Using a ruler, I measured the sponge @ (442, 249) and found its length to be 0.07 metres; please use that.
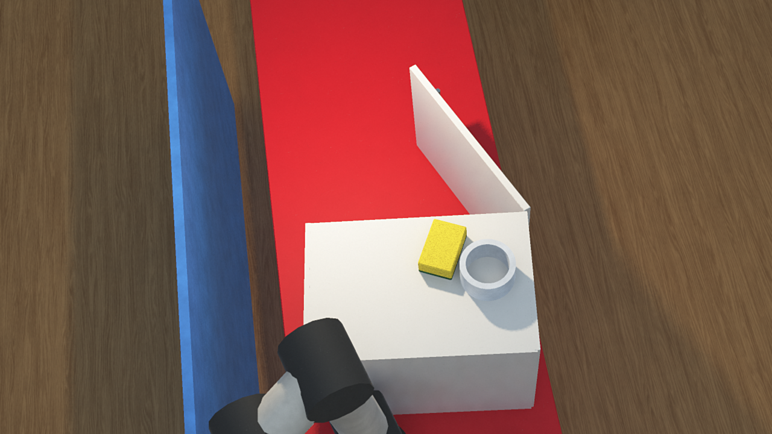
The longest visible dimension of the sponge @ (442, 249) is 0.07 metres.
